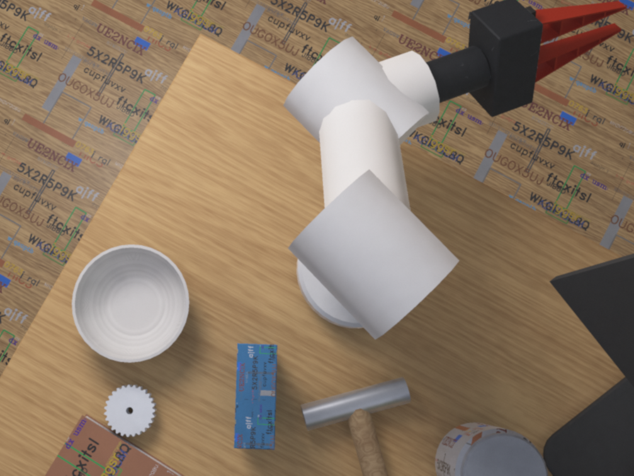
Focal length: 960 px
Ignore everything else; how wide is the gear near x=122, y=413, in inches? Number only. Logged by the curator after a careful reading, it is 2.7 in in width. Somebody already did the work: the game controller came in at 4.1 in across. 2.7
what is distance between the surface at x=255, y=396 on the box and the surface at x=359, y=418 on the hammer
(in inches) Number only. 9.6
